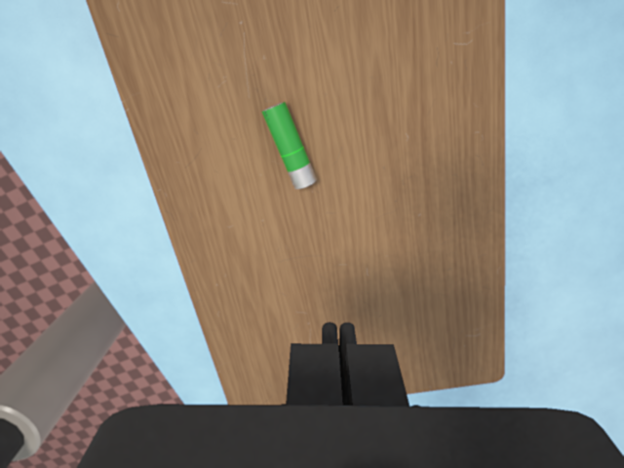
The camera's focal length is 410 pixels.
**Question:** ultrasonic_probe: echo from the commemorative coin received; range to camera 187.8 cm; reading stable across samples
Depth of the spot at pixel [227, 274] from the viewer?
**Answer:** Around 40.3 cm

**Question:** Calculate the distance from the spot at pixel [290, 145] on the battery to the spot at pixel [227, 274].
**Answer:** Around 14.8 cm

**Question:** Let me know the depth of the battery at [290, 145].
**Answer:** Around 33.2 cm

